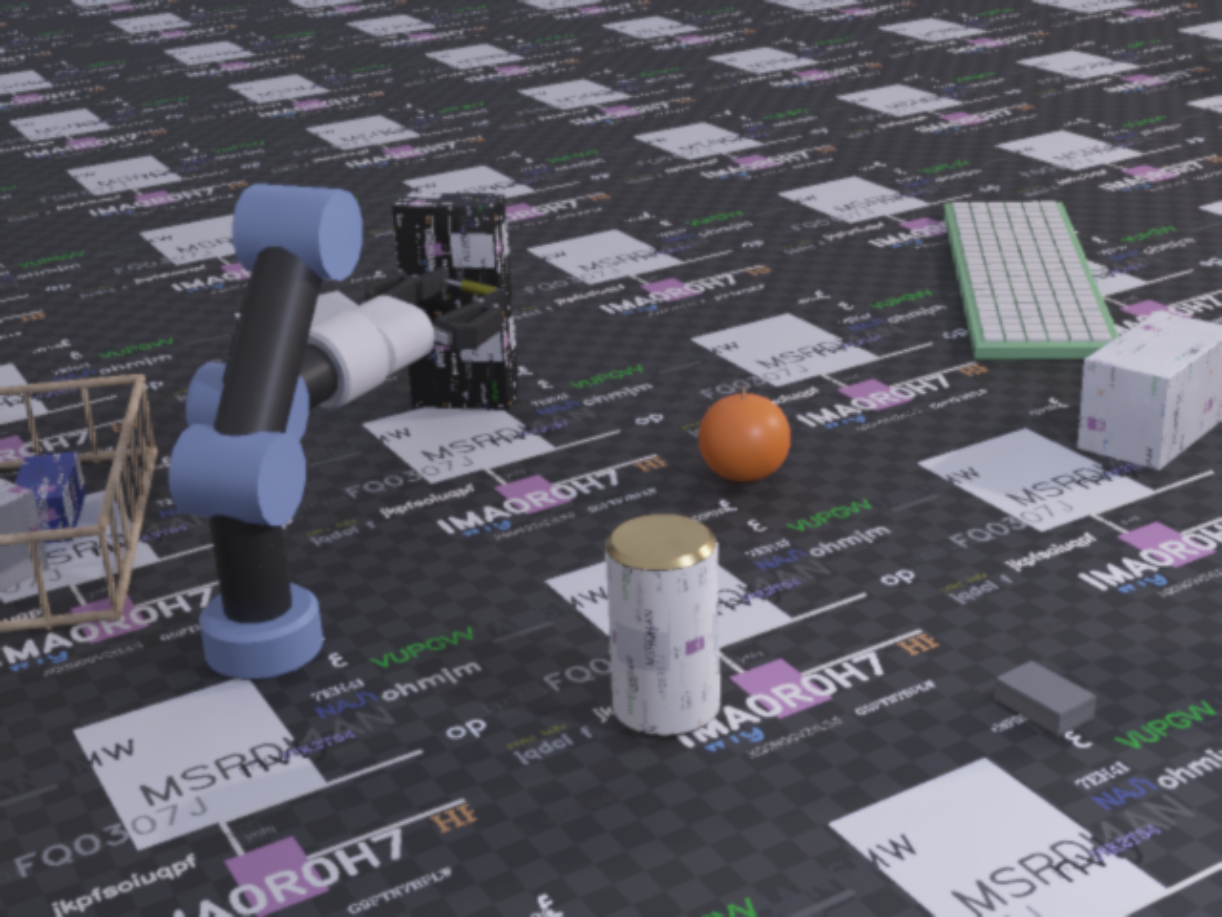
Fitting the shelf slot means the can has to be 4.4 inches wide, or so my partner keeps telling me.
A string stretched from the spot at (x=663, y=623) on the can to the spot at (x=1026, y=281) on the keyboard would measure 32.6 inches.
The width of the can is 2.5 inches.
